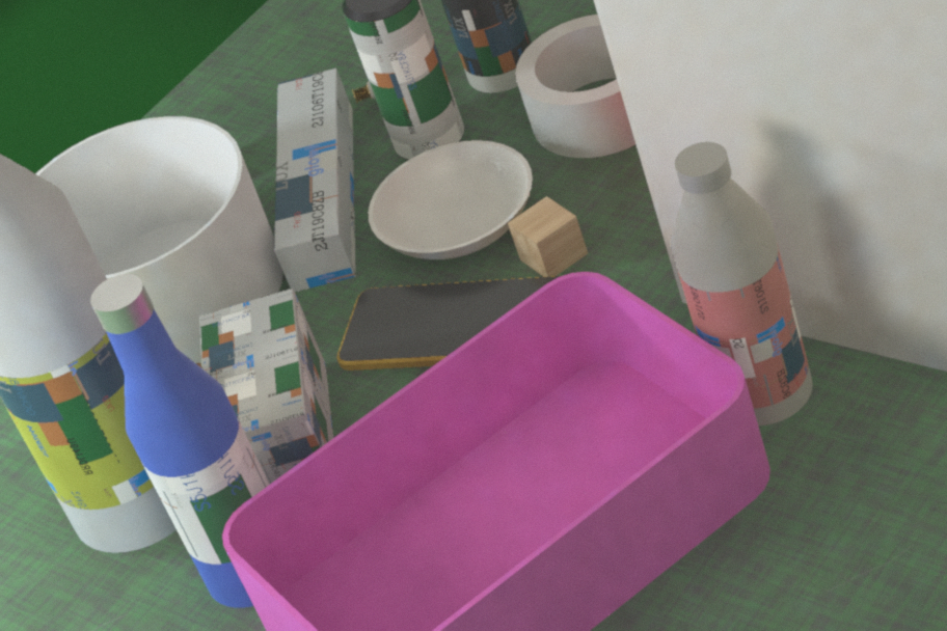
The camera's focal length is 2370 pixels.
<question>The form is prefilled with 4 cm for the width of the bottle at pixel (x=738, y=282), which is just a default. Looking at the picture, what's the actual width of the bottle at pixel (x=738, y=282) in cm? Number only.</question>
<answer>6</answer>
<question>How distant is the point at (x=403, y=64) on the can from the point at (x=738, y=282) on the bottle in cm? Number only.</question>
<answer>39</answer>
